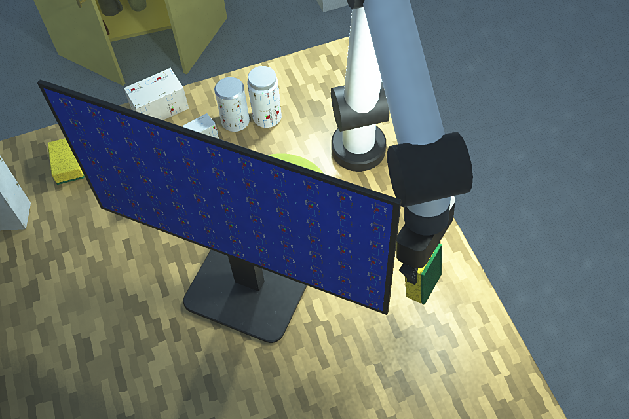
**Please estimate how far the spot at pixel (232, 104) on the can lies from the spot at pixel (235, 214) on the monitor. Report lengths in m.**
~0.48 m.

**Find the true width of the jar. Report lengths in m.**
~0.06 m.

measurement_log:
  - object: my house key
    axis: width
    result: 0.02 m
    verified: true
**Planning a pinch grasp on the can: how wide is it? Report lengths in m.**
~0.06 m.

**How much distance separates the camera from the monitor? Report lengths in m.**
~1.27 m.

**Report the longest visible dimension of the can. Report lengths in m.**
~0.13 m.

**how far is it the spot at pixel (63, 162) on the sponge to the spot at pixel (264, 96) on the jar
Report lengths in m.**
~0.47 m.

